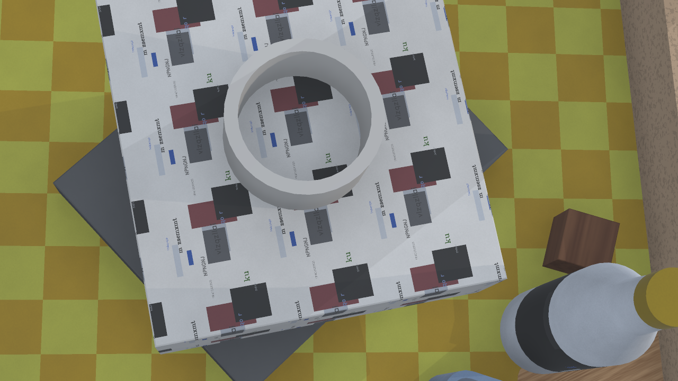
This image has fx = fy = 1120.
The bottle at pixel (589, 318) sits 62.5 centimeters from the camera.
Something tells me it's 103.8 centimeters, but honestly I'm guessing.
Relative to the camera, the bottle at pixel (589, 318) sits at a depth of 62.5 centimeters.
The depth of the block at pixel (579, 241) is 76.4 centimeters.
